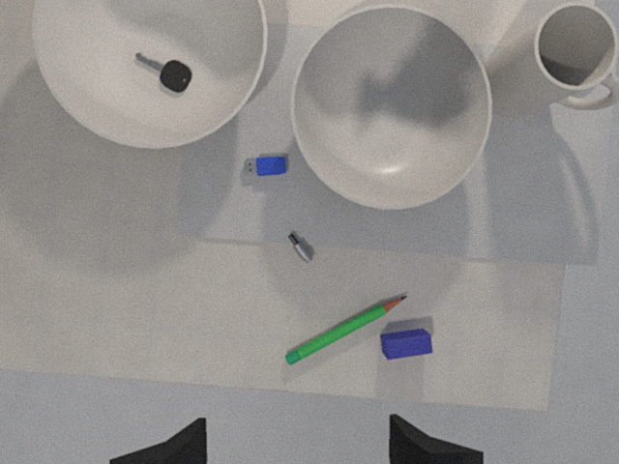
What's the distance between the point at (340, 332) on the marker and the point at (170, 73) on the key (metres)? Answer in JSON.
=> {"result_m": 0.29}
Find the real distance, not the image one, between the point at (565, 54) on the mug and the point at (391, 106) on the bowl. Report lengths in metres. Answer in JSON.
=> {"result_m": 0.16}
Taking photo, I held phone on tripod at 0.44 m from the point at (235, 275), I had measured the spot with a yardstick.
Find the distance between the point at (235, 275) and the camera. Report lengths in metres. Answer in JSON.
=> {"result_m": 0.44}
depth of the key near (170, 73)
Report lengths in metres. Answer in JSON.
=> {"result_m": 0.42}
